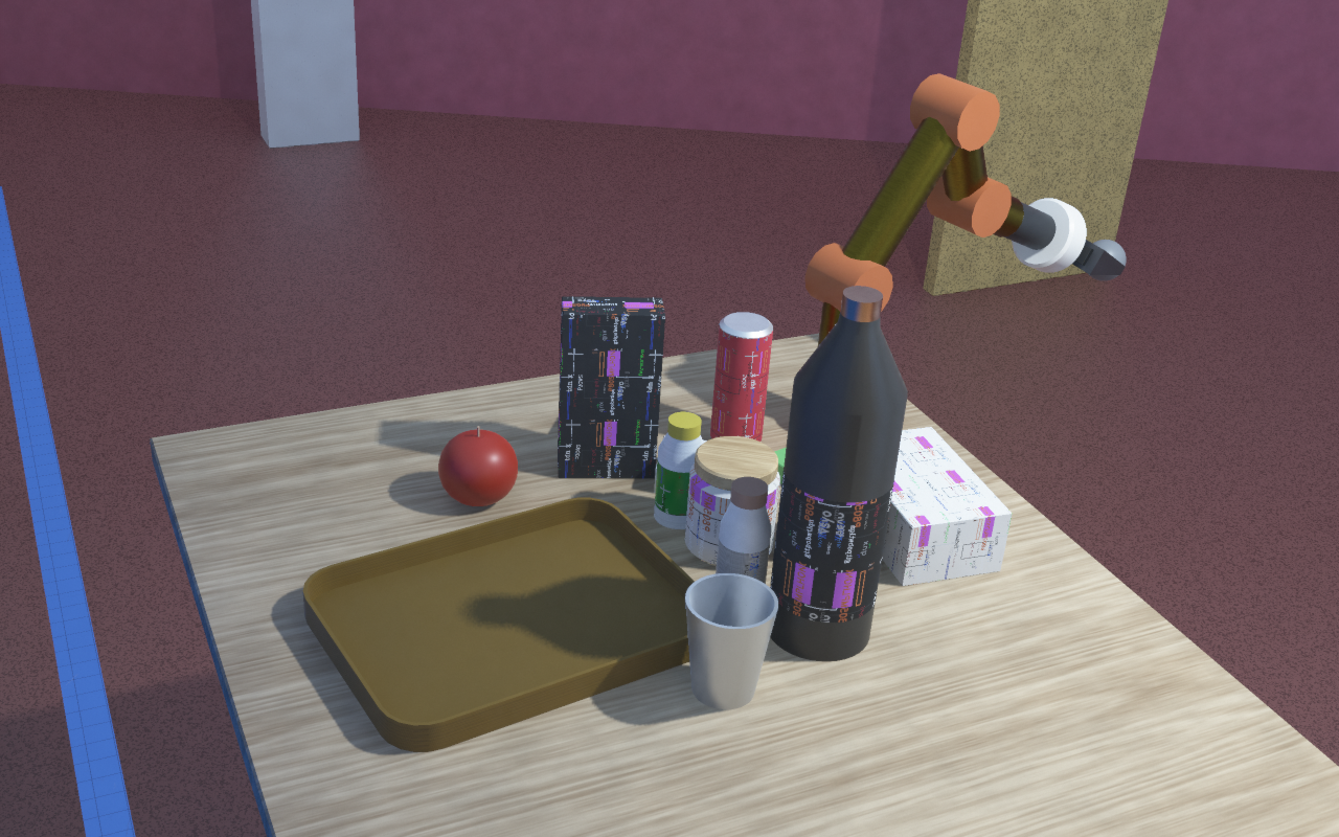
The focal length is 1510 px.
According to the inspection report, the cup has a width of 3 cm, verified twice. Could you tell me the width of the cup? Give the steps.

Physical span ≈ 3.0 cm (given)
So the width is 3.0 cm.
